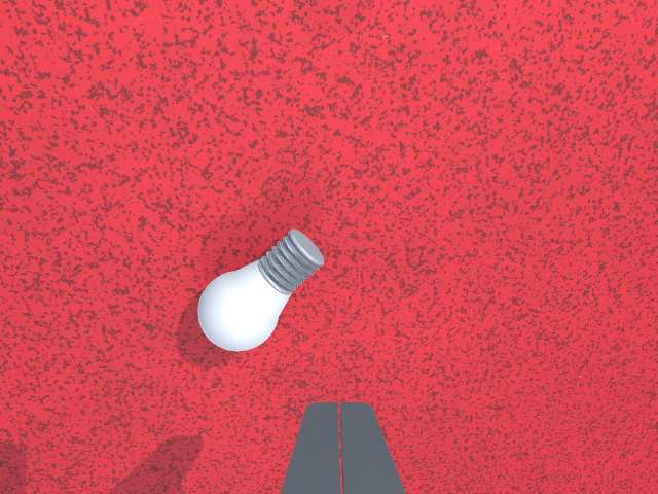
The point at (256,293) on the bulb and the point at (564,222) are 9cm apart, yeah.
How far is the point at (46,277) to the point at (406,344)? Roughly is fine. Straight line: 10cm.
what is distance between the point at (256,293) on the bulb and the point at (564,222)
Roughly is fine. It comes to 9cm.
